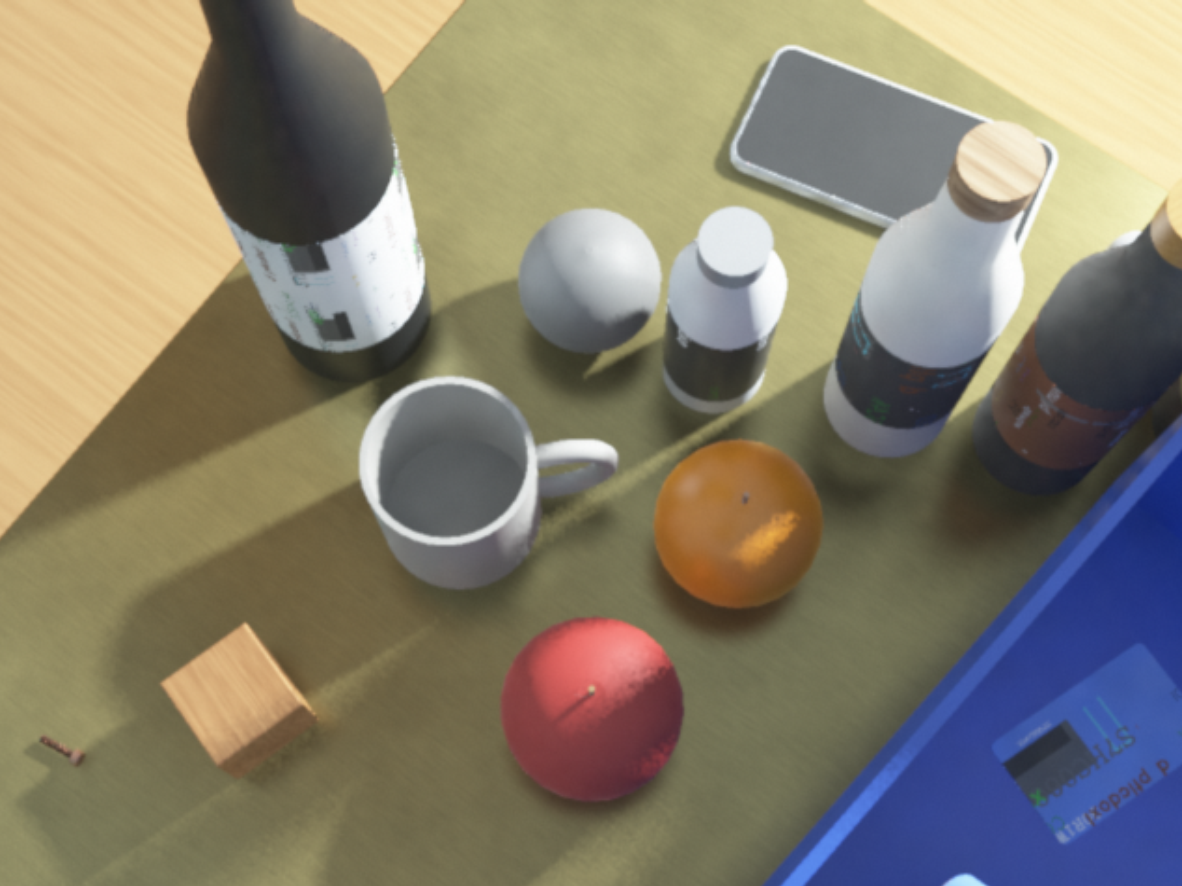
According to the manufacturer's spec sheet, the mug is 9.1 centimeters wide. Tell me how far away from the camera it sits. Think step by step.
Real span = 9.1 cm (your figure)
Edge pixels: (399, 392), (535, 535)
Span in the image = √((535 − 399)² + (535 − 392)²) = 197 px
Focal length ≈ 1650 px
Depth = focal length × real span / span in the image = 1650 × 9.1 / 197 = 76.2 cm
